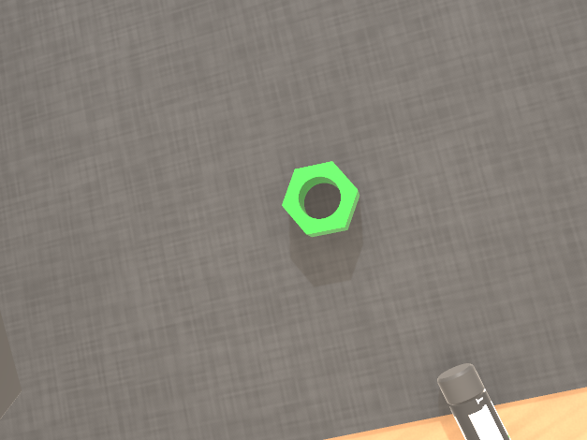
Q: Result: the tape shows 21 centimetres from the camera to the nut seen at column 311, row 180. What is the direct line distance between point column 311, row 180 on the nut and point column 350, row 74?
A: 5.2 centimetres
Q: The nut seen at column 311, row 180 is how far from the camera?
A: 21 centimetres
